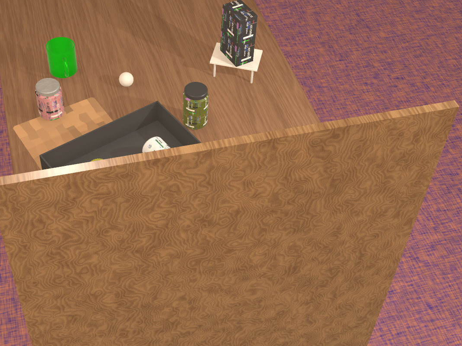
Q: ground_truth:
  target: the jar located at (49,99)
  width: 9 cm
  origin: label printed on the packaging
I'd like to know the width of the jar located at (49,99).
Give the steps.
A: True size ≈ 9.0 cm, as given
Answer: 9.0 cm
